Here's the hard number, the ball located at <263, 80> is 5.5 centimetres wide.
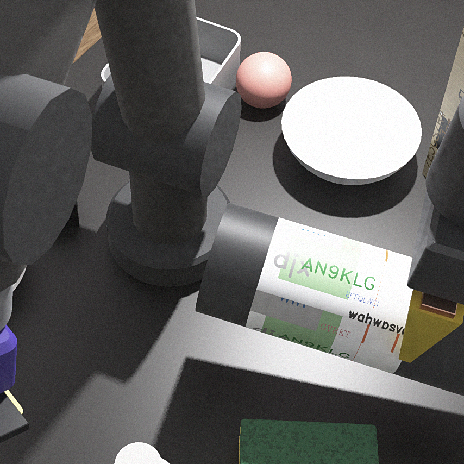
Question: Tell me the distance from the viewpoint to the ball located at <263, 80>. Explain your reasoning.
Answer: Actual size ≈ 5.5 cm (as stated)
Edges: (236, 80), (291, 80)
Apparent size = 291 - 236 = 55 px
Focal length ≈ 1000 px
Depth = focal length × actual size / apparent size = 1000 × 5.5 / 55 = 100.0 cm
